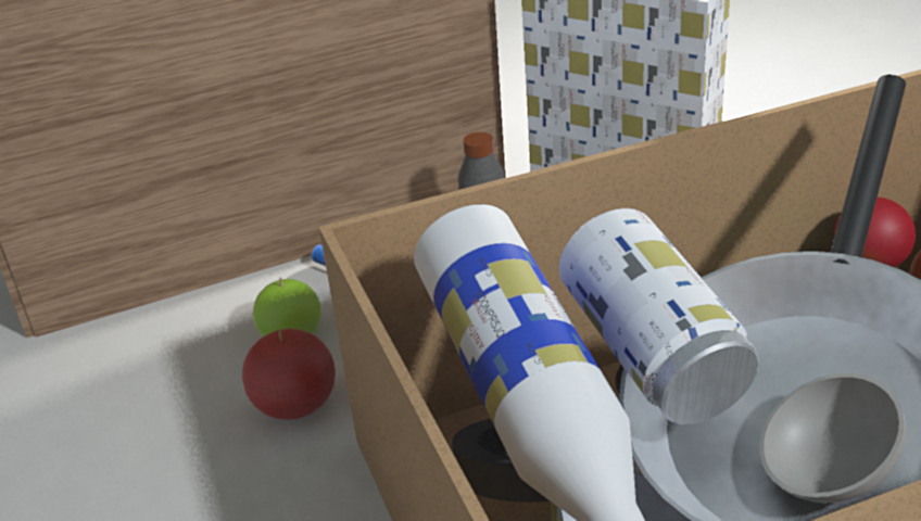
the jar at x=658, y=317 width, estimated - 7 cm
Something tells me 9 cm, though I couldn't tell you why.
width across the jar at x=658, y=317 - 7 cm
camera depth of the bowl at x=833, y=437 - 74 cm
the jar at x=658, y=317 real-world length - 16 cm
